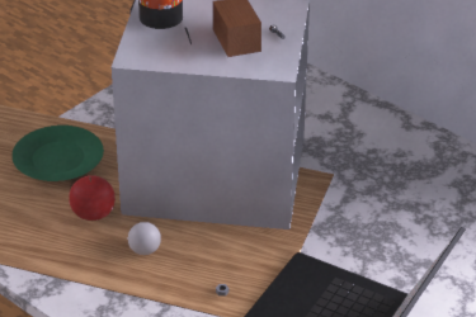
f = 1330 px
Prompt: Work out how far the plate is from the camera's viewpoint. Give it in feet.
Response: 8.3

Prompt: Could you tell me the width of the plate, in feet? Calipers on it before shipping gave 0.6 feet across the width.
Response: 0.6

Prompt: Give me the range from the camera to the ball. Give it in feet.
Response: 8.1

